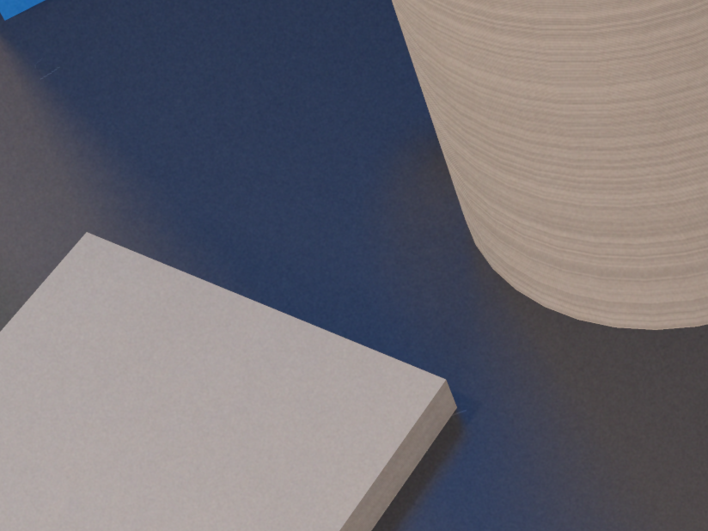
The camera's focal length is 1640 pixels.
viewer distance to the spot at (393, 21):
30.1 cm
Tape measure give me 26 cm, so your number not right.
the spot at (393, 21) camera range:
26 cm
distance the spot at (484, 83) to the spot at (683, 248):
3.3 cm
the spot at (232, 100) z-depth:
25.9 cm
